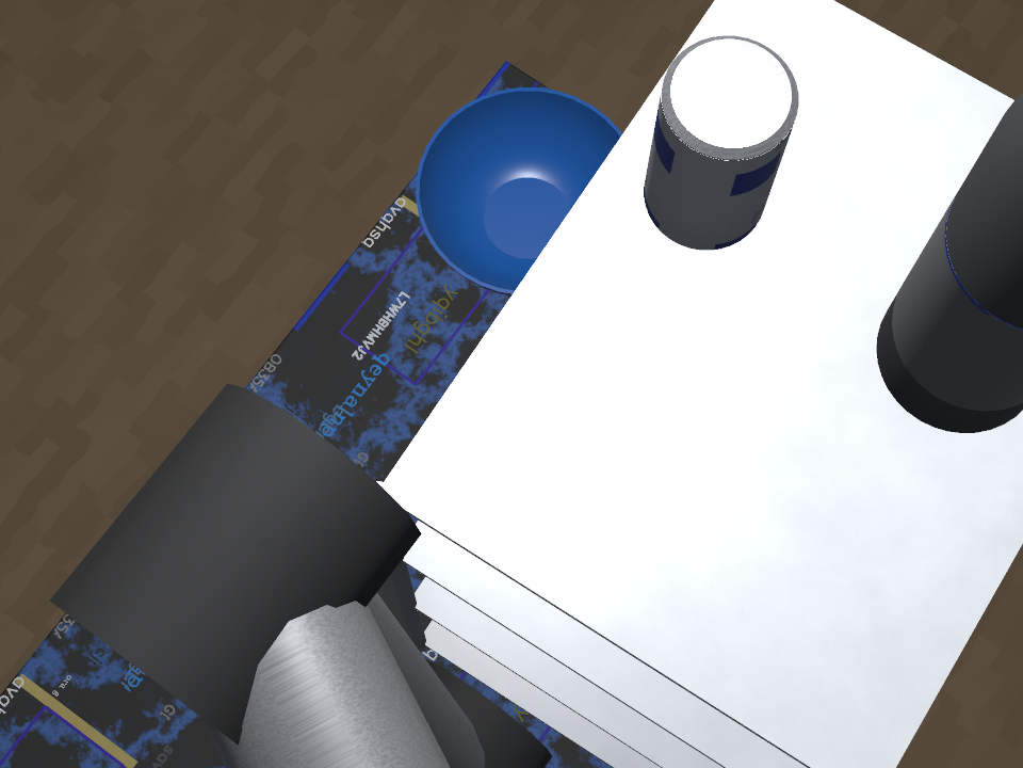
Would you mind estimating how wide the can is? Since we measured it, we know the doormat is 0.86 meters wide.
0.064 meters.
